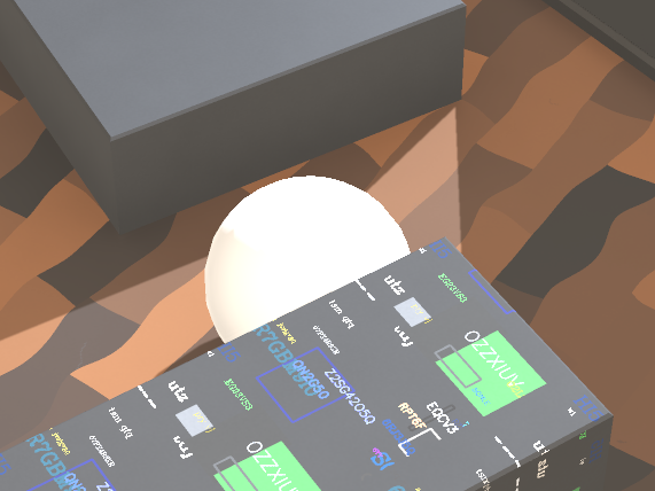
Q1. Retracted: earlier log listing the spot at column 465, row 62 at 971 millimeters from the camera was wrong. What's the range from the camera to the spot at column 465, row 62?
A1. approximately 708 millimeters

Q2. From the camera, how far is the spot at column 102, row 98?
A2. approximately 639 millimeters

